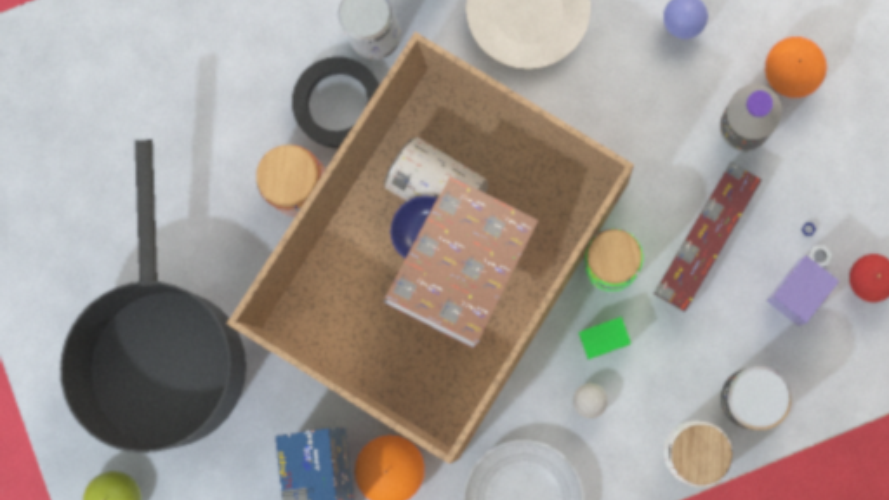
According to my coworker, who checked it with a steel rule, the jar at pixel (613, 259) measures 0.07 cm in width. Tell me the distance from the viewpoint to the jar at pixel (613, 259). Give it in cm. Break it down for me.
0.07 cm can't be right, so I'll go by the picture.
True size ≈ 6.5 cm
Edge pixels: (586, 260), (641, 260)
Size in the image = 641 - 586 = 55 px
Focal length ≈ 1670 px
Distance from the camera = focal length * true size / size in the image = 1670 * 6.5 / 55 = 197.4 cm
